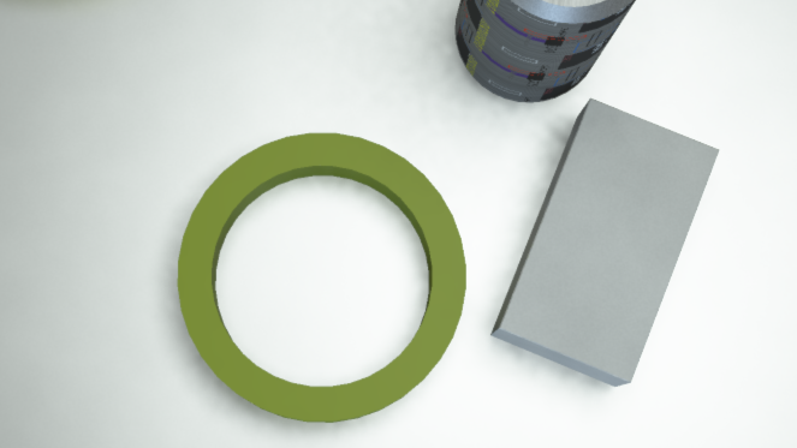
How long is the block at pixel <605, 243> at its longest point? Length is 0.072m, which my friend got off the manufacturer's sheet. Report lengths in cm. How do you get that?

Actual span = 7.2 cm (your figure)
There's nothing to calculate: the length is 7.2 cm.
